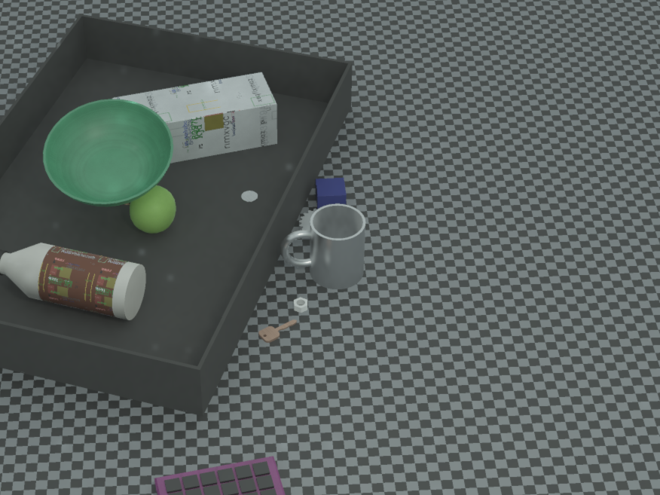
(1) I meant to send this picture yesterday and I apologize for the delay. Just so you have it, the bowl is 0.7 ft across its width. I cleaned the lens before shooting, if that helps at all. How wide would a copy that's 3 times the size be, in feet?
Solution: 2.1 ft
